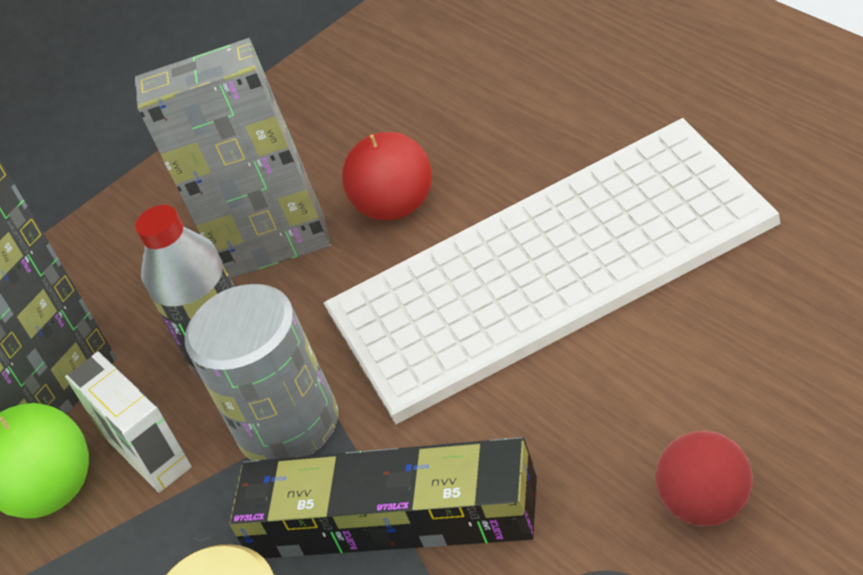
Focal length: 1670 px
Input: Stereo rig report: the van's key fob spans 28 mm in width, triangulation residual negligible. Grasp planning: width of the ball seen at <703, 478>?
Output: 55 mm
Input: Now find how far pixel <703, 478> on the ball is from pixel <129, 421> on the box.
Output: 382 mm
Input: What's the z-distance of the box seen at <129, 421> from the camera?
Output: 1110 mm
